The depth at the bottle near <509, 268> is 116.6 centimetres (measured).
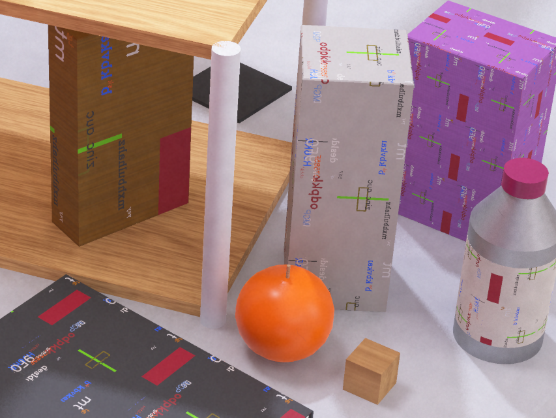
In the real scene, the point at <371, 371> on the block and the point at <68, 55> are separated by 29.9 centimetres, point to point.
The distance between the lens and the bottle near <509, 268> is 116.6 centimetres.
